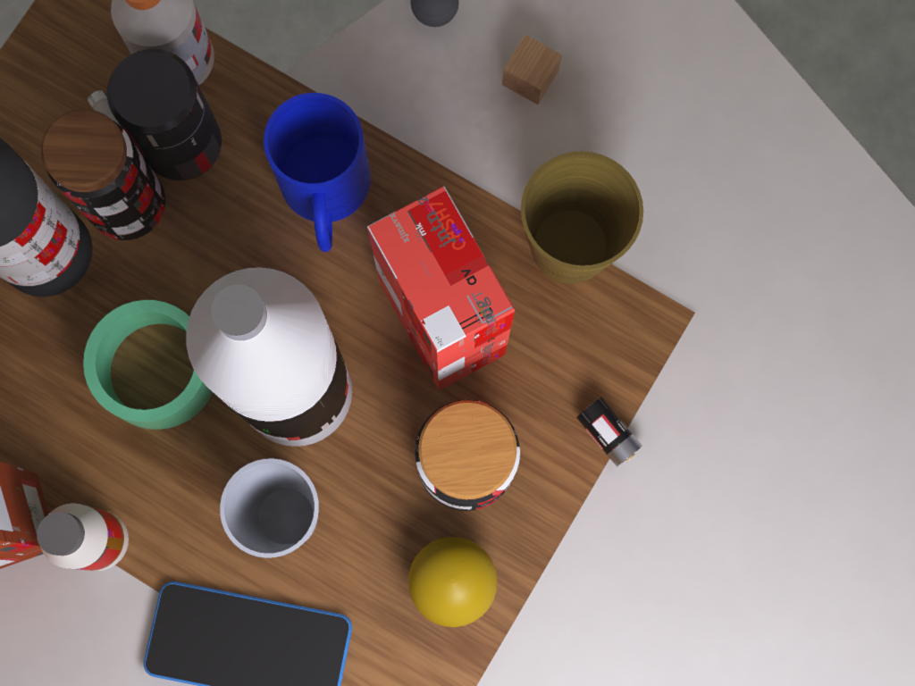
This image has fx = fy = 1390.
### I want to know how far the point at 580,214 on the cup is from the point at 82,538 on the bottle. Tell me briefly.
About 45.9 centimetres apart.

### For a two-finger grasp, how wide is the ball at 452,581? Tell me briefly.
Around 6.4 centimetres, I'd say.

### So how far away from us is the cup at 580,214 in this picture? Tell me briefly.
Close to 112.2 centimetres.

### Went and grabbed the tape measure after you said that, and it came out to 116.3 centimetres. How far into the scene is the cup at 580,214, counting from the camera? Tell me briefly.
From what you told me, 116.3 centimetres.

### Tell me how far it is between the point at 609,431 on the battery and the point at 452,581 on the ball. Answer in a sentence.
I get 17.8 centimetres.

